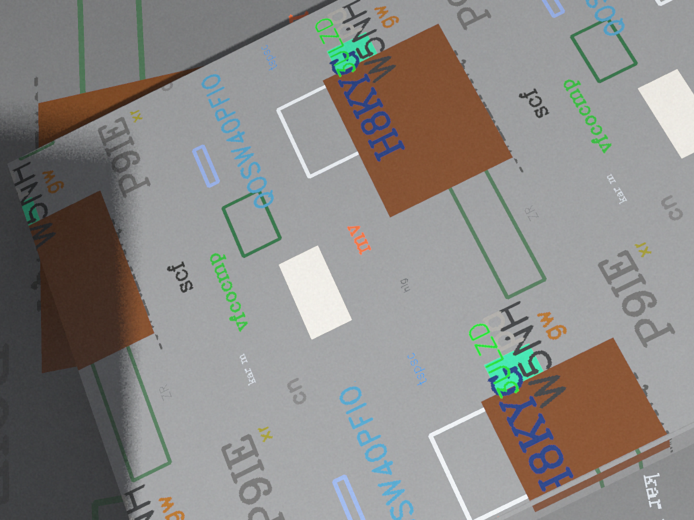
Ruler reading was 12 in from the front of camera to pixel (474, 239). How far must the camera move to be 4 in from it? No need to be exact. 8 in
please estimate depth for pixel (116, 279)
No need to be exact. About 13 in
